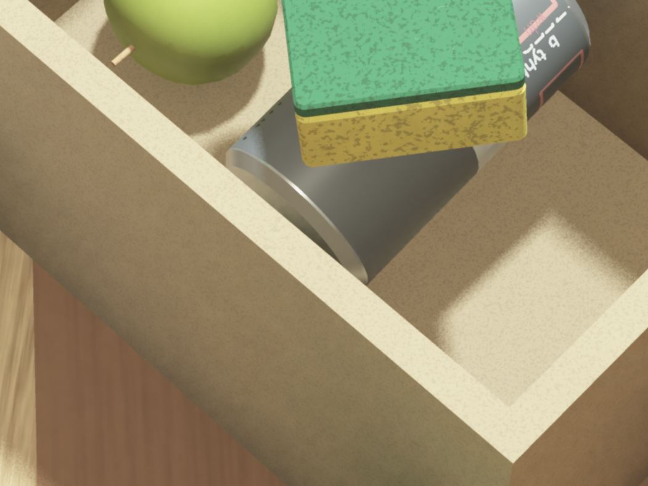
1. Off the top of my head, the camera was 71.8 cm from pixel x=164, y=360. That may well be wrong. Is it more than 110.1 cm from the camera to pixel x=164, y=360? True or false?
False
